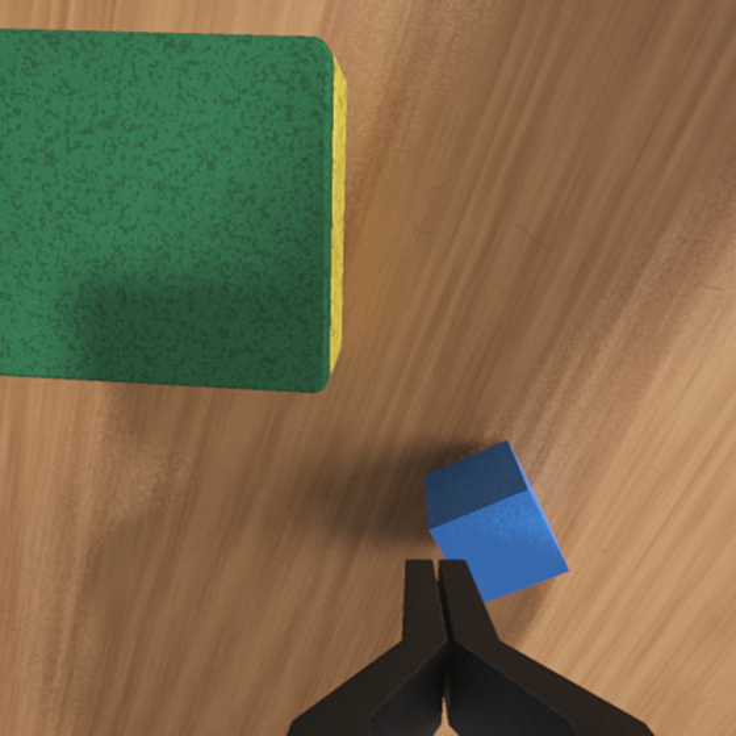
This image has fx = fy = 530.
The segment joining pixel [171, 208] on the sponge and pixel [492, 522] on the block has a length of 101 mm.
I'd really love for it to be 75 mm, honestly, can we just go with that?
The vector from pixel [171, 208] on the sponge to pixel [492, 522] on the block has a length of 101 mm.
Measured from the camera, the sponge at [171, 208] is 105 mm away.
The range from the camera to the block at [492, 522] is 129 mm.
